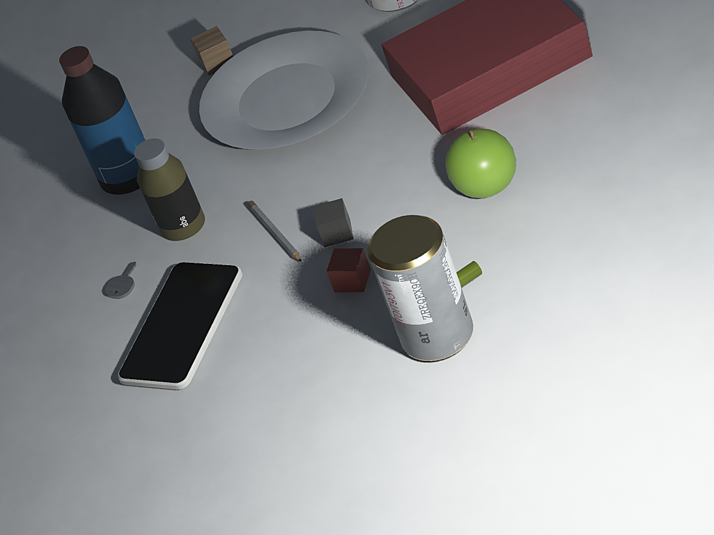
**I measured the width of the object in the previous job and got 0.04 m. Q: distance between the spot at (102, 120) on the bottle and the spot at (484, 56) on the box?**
0.37 m

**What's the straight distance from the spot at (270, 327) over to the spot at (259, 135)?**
0.26 m

